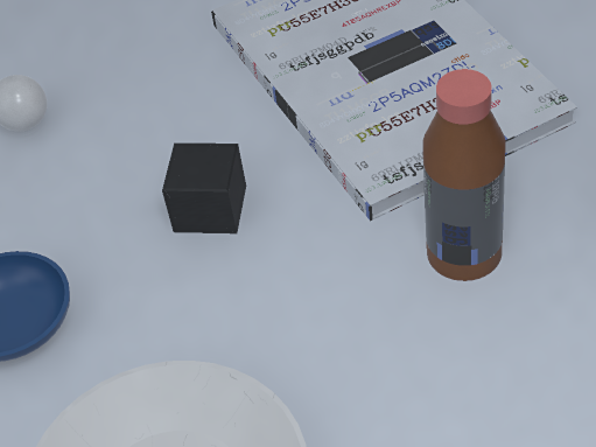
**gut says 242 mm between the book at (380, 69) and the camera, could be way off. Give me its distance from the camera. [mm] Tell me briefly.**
872 mm.

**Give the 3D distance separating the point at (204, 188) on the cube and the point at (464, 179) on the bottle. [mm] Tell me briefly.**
Close to 173 mm.

